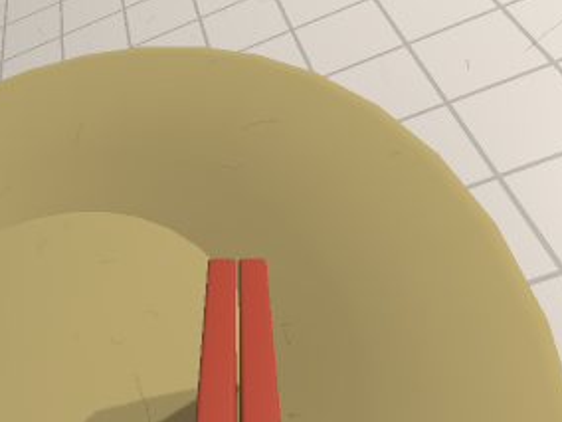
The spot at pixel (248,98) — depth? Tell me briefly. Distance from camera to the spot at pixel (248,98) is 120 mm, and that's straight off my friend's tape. 120 mm, going by the figure you gave.
